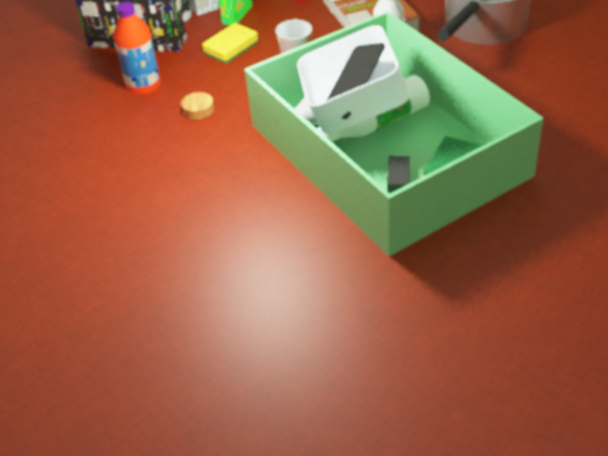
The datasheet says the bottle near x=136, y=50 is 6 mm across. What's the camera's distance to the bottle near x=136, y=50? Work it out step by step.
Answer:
6 mm can't be right, so I'll go by the picture.
Actual size ≈ 6.0 cm
Edge pixels: (119, 52), (151, 43)
Apparent size = √((151 − 119)² + (52 − 43)²) = 33 px
Focal length ≈ 880 px
Depth = focal length × actual size ÷ apparent size = 880 × 6.0 ÷ 33 = 160.0 cm
